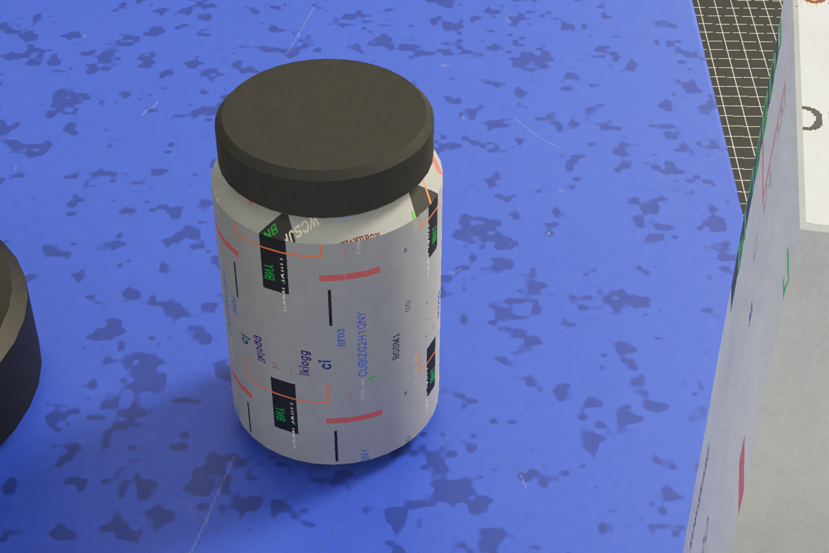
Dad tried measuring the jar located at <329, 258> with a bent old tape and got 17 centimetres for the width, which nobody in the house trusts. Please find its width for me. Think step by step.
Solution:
Distance ≈ 40.2 cm
Edges: (218, 259), (441, 263)
Span in pixels = √((441 - 218)² + (263 - 259)²) = 223 px
Focal length ≈ 1450 px
True span = distance × span in pixels / focal length = 40.2 × 223 / 1450 = 6.2 cm
